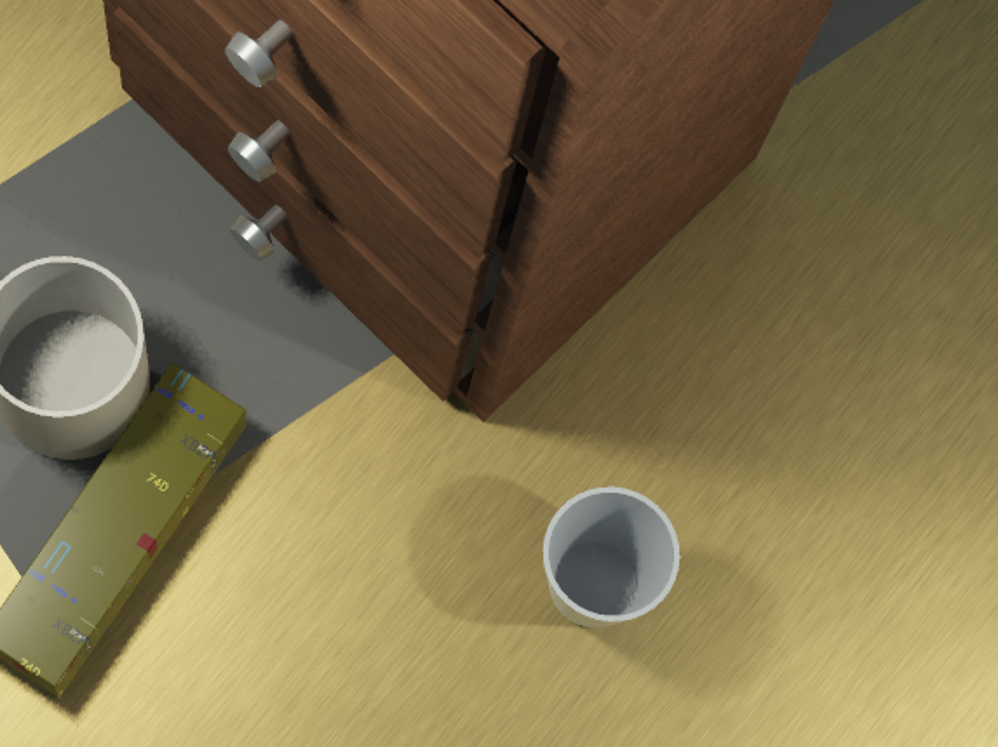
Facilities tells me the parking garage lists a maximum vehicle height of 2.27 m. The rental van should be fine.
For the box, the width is 0.05 m.
